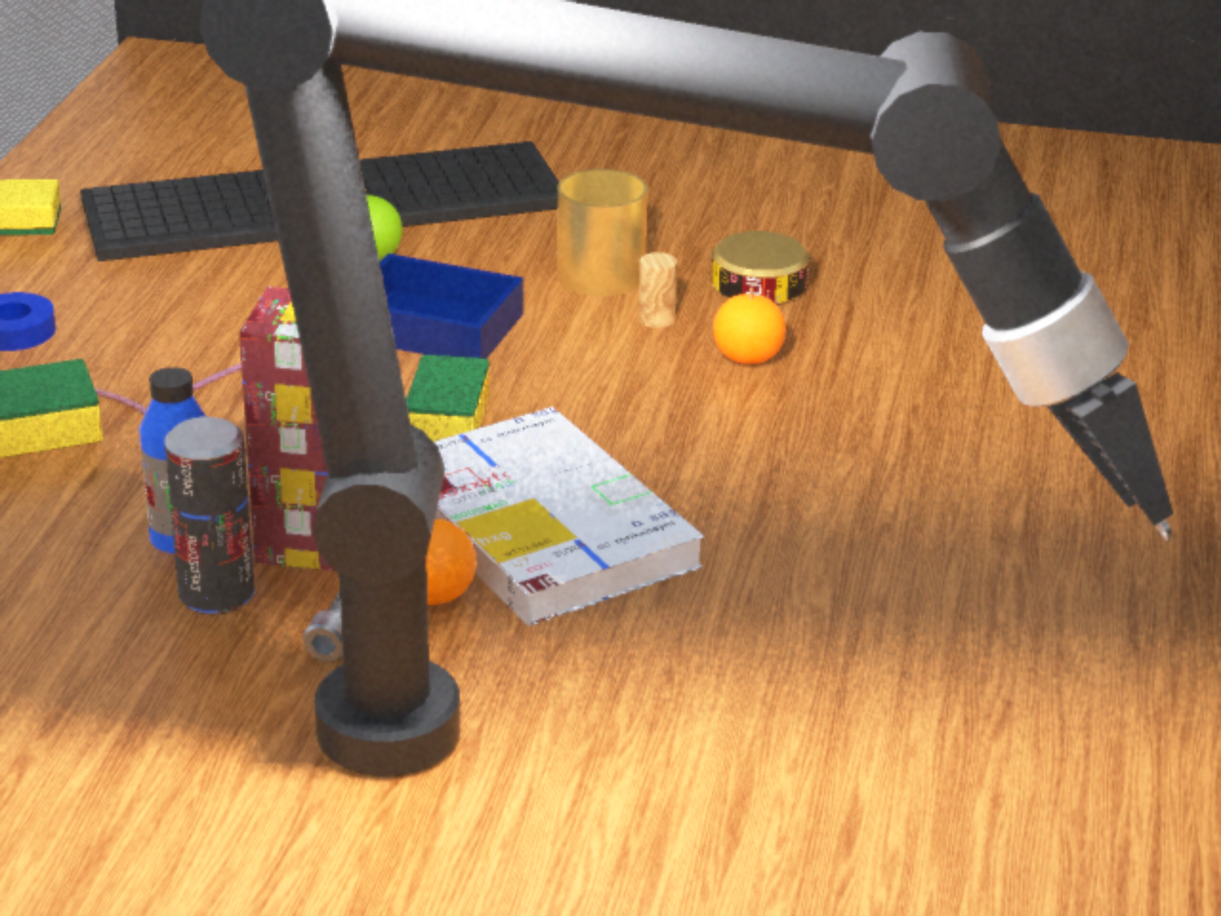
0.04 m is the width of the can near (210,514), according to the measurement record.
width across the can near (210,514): 0.04 m.
